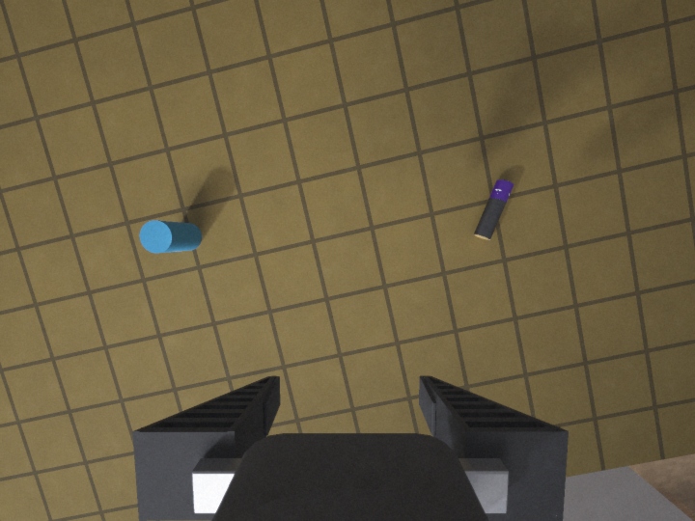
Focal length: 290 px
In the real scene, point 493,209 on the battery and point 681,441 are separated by 28.4 centimeters, point to point.
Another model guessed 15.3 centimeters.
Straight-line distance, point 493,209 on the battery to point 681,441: 28.4 centimeters.
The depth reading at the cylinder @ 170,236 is 22.2 centimeters.
